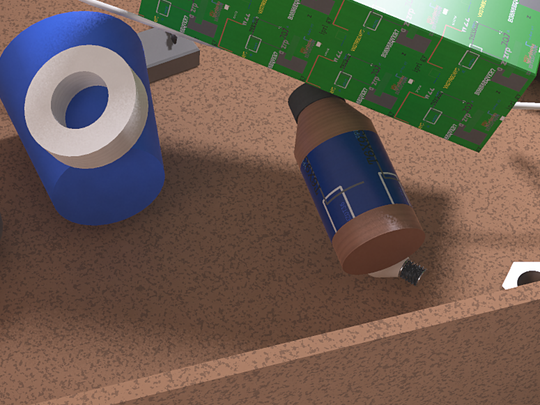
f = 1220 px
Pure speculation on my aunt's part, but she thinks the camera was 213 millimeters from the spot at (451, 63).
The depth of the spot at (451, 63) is 609 millimeters.
